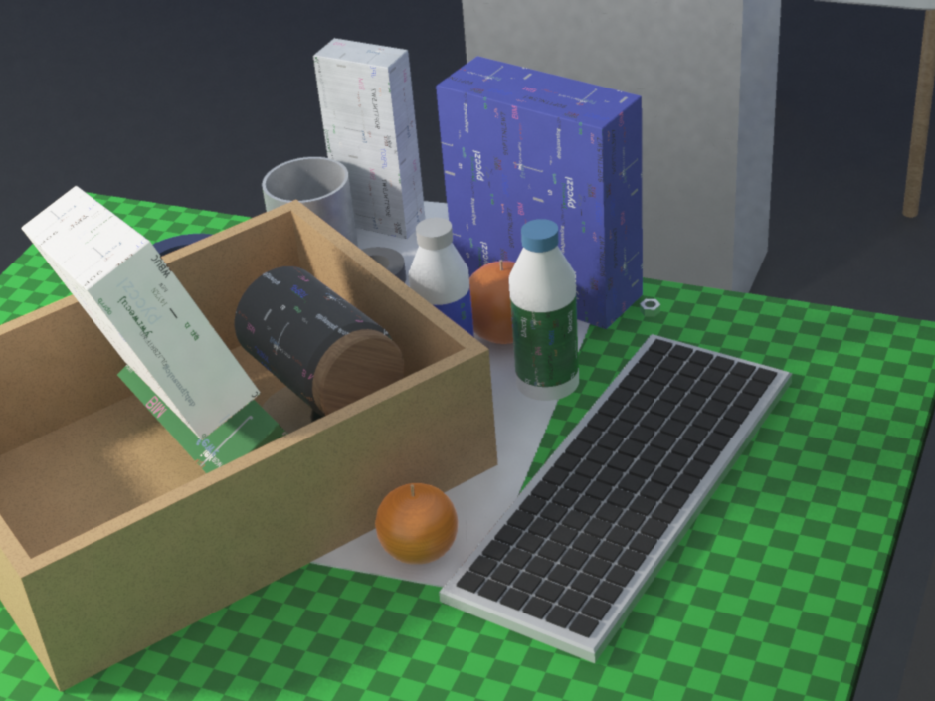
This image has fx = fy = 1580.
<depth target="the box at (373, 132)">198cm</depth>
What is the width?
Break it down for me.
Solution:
Depth ≈ 198.0 cm, as given
Edges: (326, 143), (415, 133)
Apparent span = √((415 − 326)² + (143 − 133)²) = 90 px
Real span = depth × apparent span ÷ focal length = 198.0 × 90 ÷ 1580 = 11.3 cm
